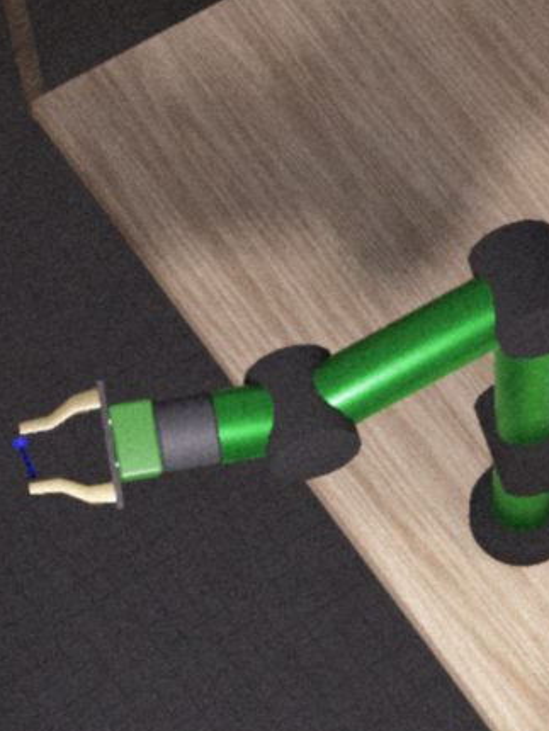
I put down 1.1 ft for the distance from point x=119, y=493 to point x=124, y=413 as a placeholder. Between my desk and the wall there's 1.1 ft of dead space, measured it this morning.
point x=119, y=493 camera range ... 6.5 ft
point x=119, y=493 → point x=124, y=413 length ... 0.2 ft
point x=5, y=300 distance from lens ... 11.3 ft
